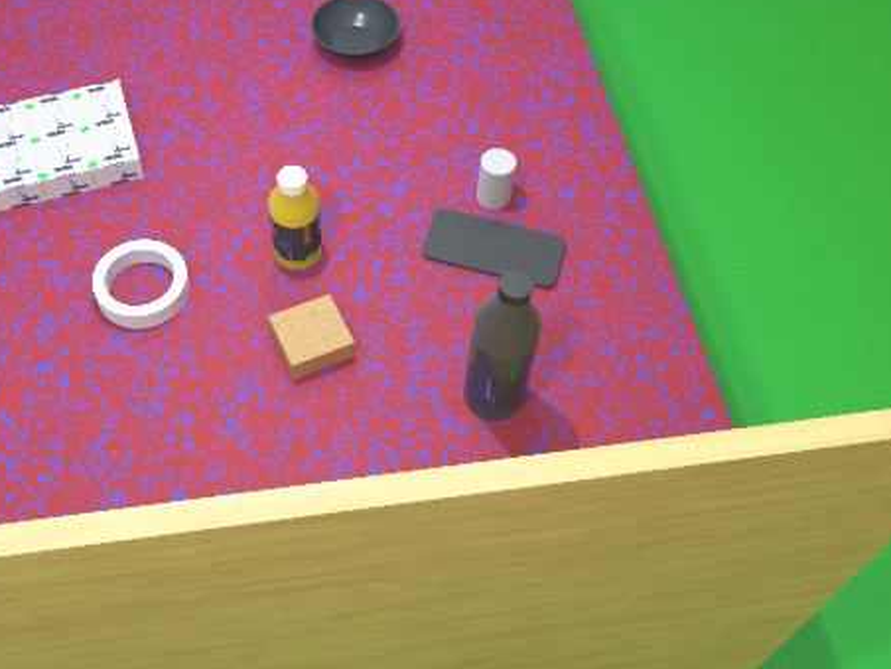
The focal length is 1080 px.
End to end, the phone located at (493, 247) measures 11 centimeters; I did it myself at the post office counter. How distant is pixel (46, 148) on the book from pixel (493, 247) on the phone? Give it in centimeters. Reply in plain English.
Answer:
The distance from pixel (493, 247) on the phone to pixel (46, 148) on the book is 39 centimeters.
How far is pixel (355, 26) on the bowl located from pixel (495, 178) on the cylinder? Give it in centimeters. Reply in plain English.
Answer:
As the crow flies, pixel (355, 26) on the bowl to pixel (495, 178) on the cylinder is 26 centimeters.
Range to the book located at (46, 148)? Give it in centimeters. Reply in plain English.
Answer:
The camera is separated from the book located at (46, 148) by 93 centimeters.
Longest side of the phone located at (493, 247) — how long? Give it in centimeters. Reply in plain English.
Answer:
The span of the phone located at (493, 247) along its longest direction is 11 centimeters.
